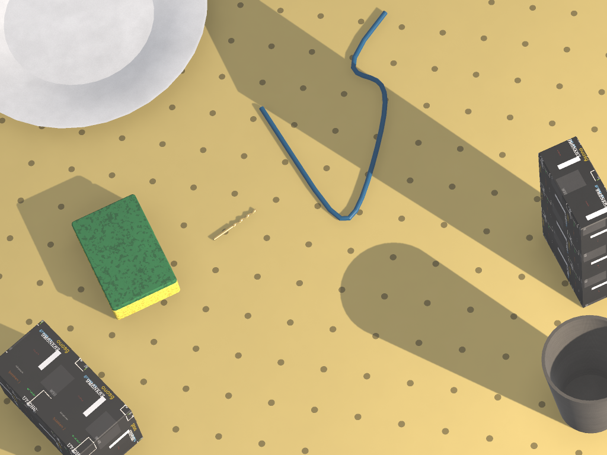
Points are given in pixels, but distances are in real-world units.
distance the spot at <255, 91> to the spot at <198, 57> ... 0.07m
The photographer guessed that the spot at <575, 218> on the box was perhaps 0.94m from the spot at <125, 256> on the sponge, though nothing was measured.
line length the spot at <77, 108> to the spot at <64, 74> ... 0.05m
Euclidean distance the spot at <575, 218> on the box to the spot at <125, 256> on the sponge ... 0.46m
